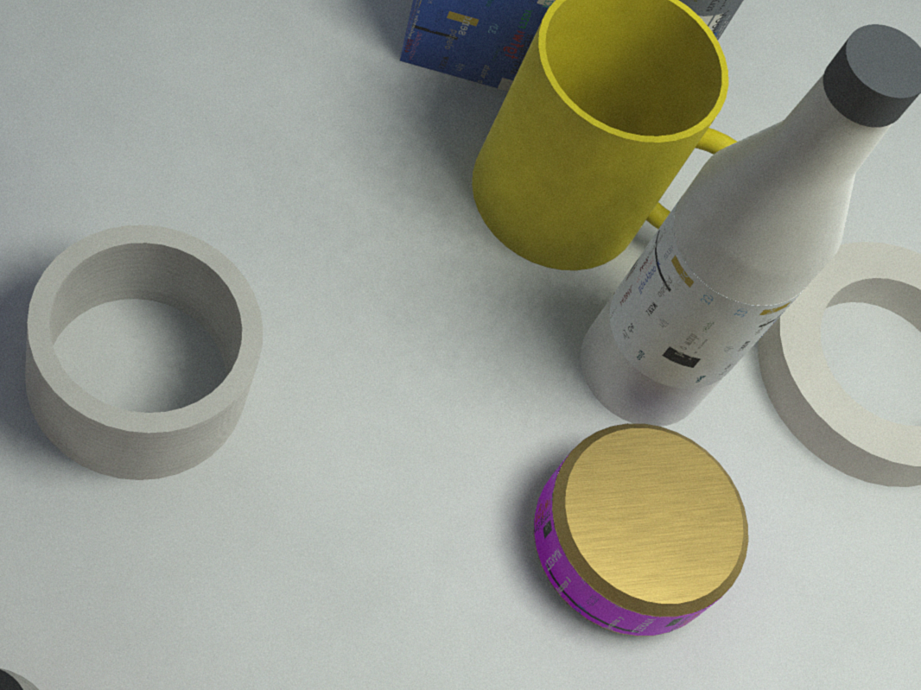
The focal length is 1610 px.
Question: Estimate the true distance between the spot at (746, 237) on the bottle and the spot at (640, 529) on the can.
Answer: 13.4cm

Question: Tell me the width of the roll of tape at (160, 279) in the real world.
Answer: 9.1cm

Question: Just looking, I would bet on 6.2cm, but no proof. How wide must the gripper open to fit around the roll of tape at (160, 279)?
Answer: 9.1cm

